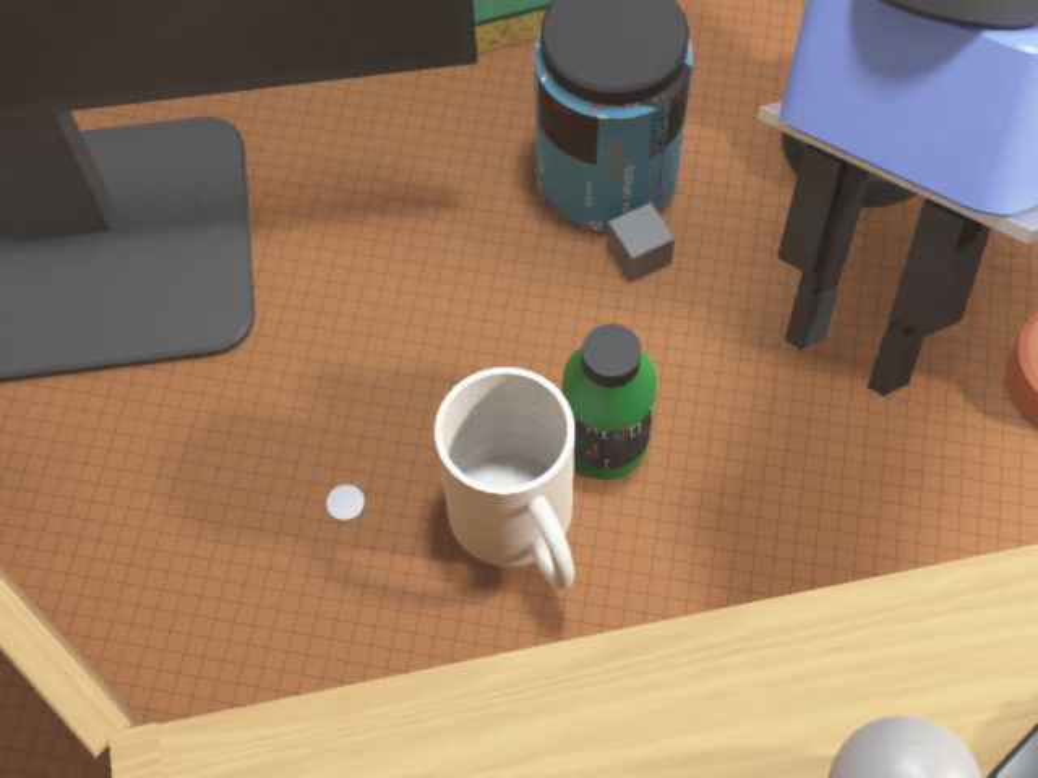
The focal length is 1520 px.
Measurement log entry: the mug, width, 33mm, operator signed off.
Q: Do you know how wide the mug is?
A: 33mm
